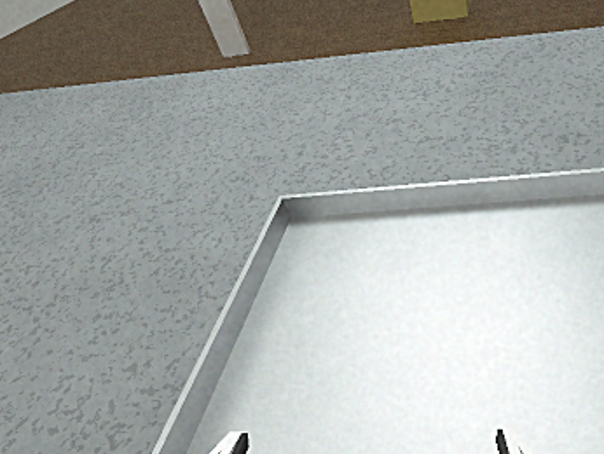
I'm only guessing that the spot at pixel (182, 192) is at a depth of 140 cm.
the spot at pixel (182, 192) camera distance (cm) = 31
